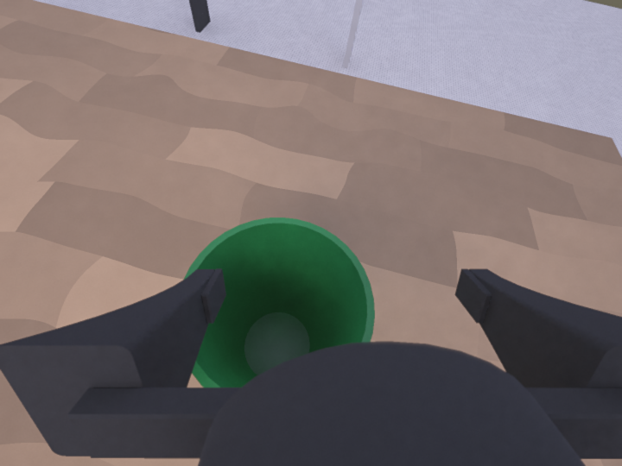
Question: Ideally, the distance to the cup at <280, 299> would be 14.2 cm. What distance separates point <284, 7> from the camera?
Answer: ~233.3 cm

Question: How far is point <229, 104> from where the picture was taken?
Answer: ~33.1 cm

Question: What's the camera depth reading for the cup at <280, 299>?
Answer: ~19.2 cm

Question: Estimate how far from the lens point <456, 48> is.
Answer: ~229.2 cm

